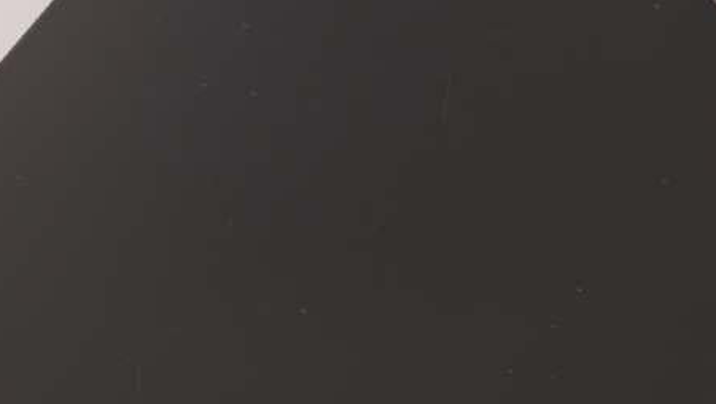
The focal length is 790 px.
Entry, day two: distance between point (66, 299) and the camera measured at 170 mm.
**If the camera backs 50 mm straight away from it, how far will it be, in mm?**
220 mm

